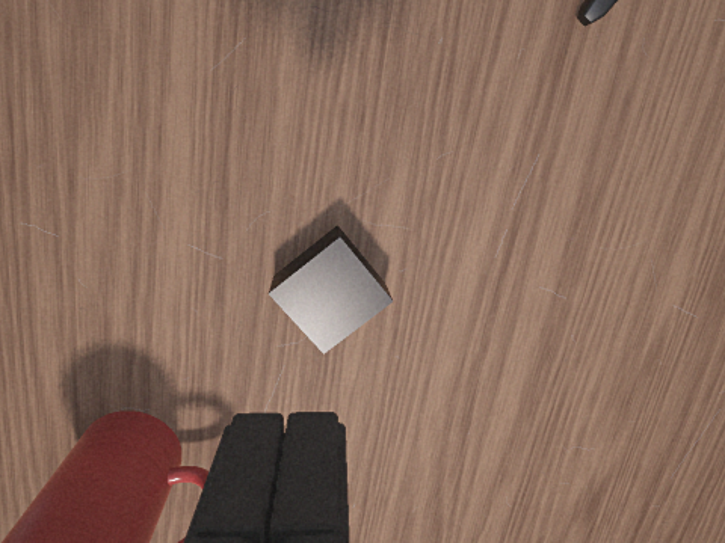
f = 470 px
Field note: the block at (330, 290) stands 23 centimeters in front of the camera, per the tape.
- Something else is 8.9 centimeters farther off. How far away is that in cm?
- 31.9 centimeters
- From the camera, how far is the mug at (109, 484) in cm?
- 21.9 centimeters
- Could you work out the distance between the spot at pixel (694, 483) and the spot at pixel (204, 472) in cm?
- 32 centimeters
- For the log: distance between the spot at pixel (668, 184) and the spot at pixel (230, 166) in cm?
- 23.4 centimeters
